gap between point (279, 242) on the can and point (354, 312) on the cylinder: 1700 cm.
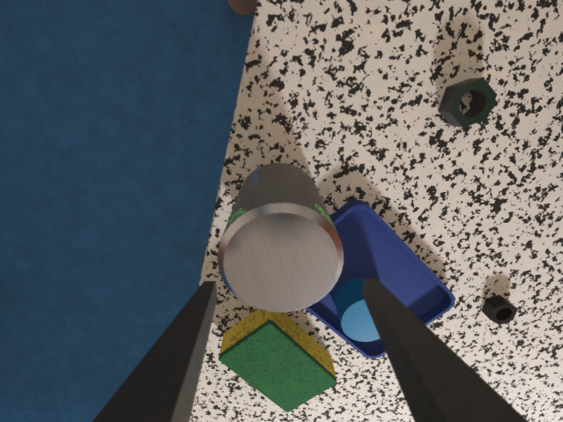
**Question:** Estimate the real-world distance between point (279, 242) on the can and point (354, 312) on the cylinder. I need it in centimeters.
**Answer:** About 15.3 cm, going by the photo. Is 1700 cm a typo?

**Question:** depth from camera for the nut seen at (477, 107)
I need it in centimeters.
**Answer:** 23.5 cm

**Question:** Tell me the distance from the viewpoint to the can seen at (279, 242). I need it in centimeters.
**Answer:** 16.2 cm

